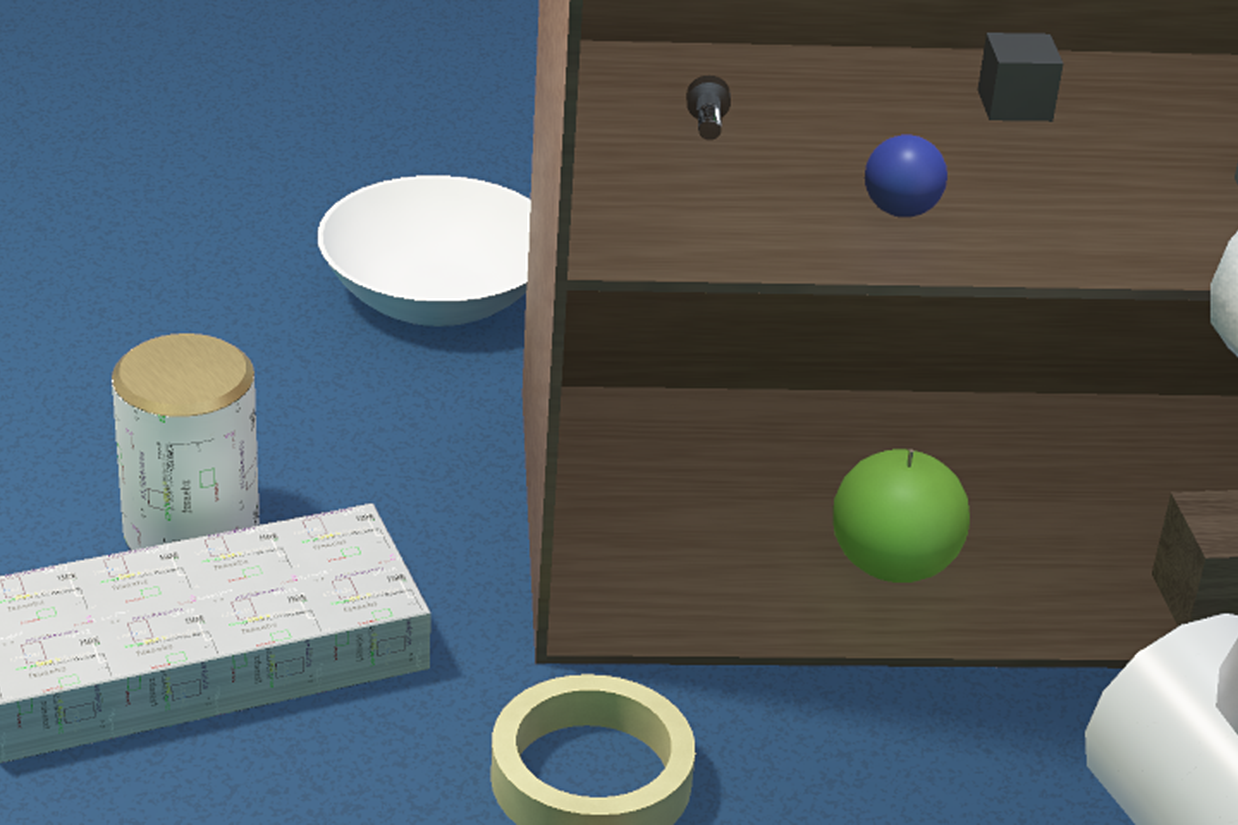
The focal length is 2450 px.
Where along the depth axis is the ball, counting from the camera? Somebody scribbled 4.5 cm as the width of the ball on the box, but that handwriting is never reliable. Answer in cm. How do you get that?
Actual span ≈ 3.8 cm
Opposite edges: (865, 177), (946, 177)
Span in pixels = 946 - 865 = 81 px
Distance from the camera = focal length × actual span / span in pixels = 2450 × 3.8 / 81 = 114.9 cm
